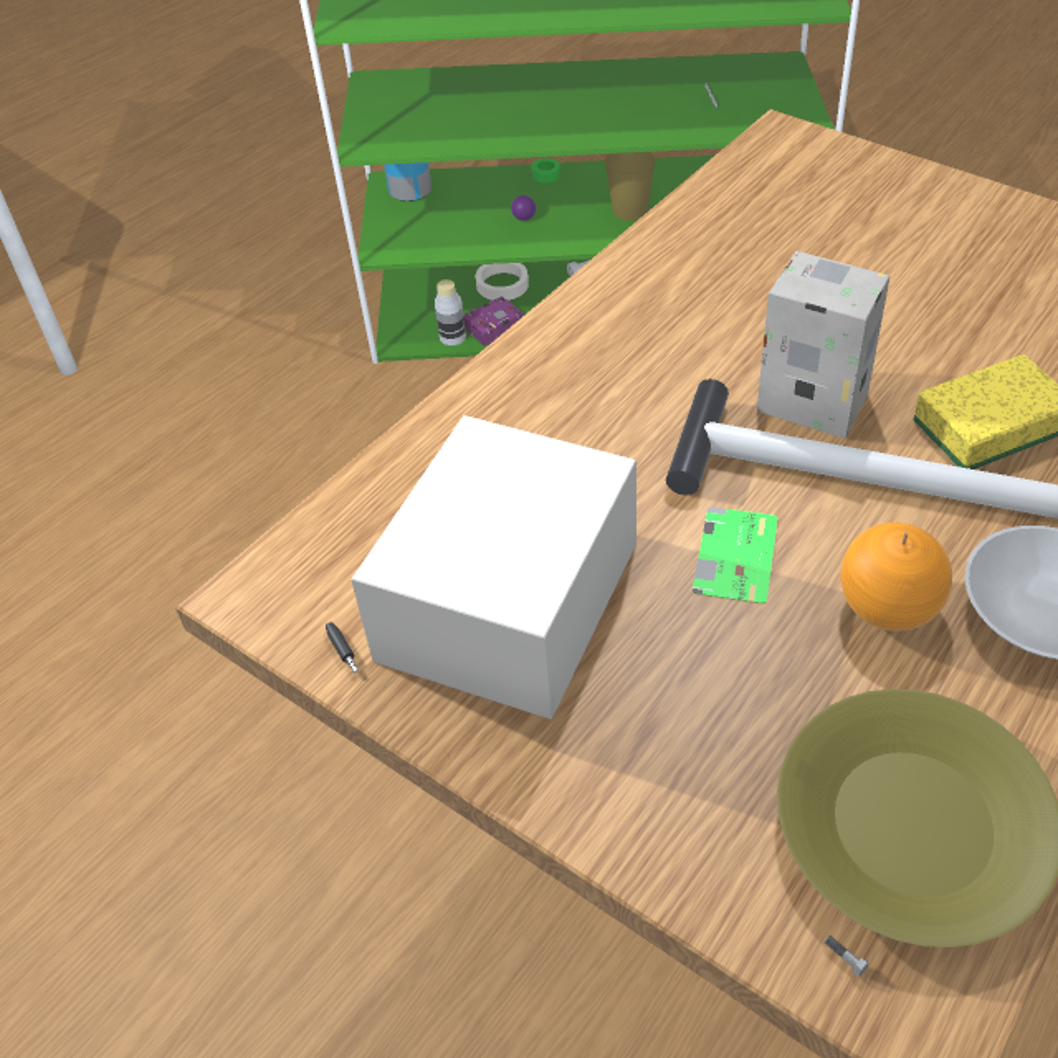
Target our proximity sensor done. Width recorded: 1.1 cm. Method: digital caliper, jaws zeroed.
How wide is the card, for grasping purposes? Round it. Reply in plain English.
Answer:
Close to 5 cm.
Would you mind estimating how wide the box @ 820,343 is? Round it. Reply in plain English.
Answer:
9 cm
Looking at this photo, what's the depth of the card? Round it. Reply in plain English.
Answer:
It's about 89 cm away.
